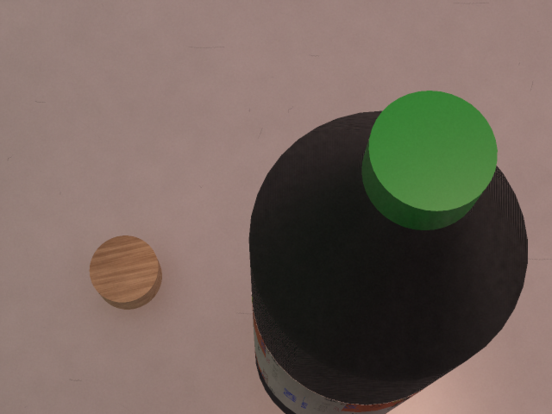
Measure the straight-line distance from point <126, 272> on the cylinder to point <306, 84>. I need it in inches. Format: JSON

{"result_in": 6.3}

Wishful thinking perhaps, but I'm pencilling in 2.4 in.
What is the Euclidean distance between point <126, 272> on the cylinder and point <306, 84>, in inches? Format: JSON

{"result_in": 6.3}

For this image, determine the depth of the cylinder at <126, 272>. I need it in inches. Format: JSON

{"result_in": 19.6}

